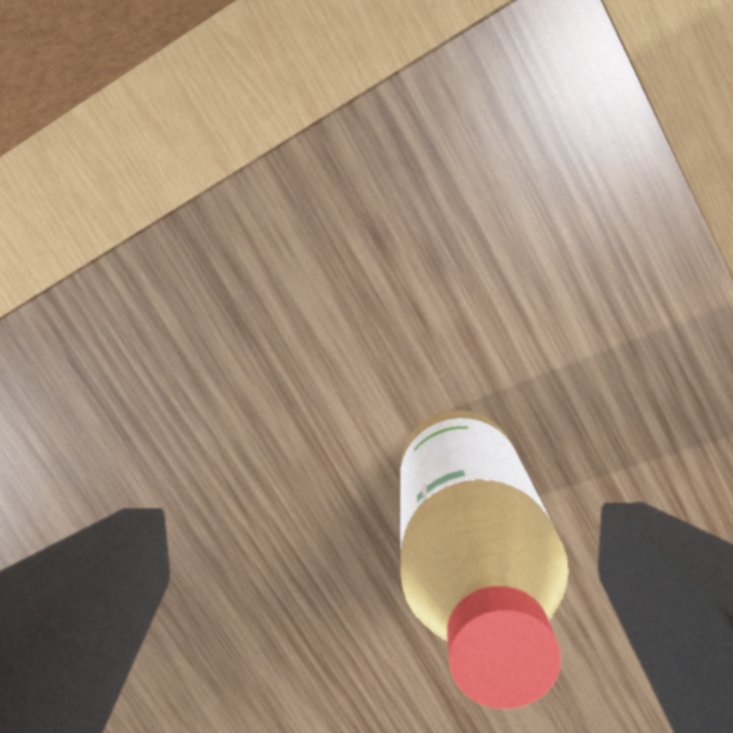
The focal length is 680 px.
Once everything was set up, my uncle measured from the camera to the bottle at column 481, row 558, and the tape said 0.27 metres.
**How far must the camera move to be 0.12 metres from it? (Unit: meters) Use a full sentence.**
That comes to 0.15 metres.

